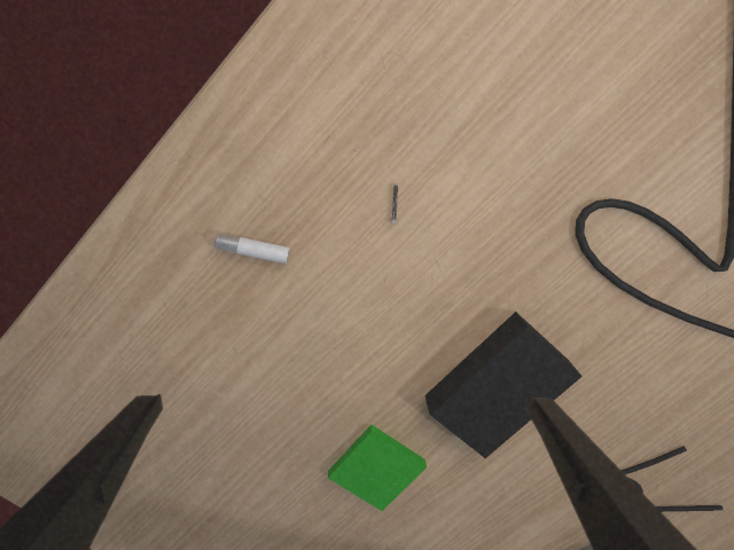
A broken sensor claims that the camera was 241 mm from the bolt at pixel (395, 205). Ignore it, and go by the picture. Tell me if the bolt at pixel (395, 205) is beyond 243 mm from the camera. yes
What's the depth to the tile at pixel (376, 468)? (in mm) approximately 357 mm
